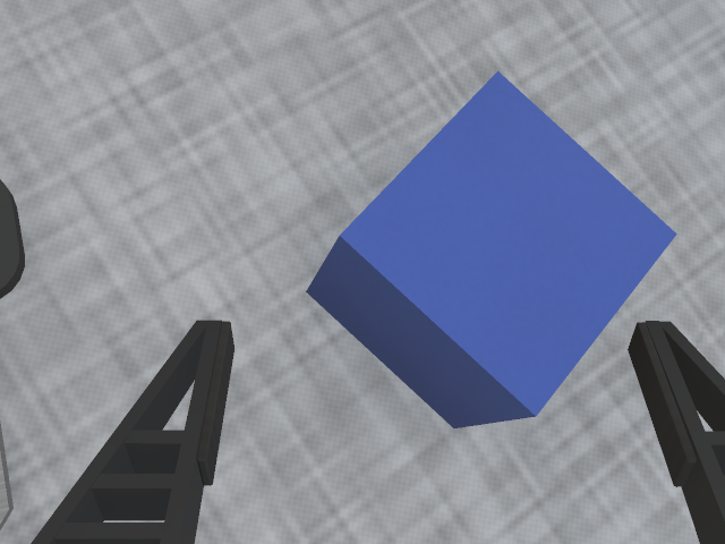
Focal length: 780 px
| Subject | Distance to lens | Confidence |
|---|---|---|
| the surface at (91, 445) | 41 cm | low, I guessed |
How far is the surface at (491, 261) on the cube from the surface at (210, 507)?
5.6 cm
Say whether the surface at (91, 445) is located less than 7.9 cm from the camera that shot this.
no
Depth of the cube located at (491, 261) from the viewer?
9.9 cm
